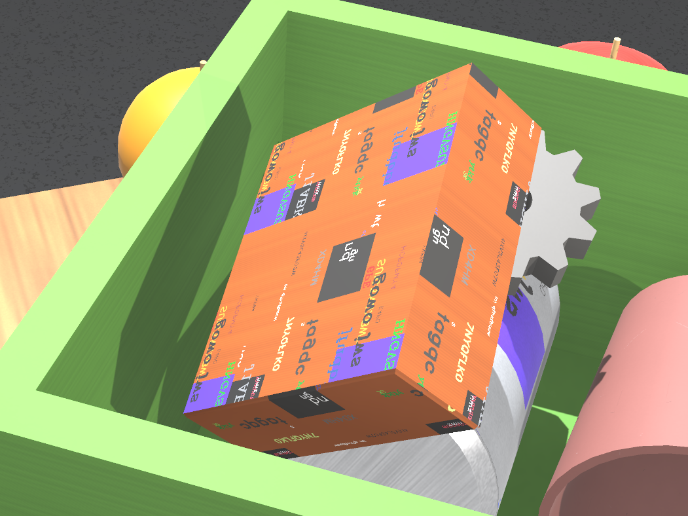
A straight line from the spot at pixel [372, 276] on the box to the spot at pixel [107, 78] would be 188.8 cm long.
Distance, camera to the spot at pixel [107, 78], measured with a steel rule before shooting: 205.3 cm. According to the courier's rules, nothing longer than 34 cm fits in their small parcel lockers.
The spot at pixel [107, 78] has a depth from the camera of 205.3 cm.
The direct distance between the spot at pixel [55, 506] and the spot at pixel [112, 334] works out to 5 cm.
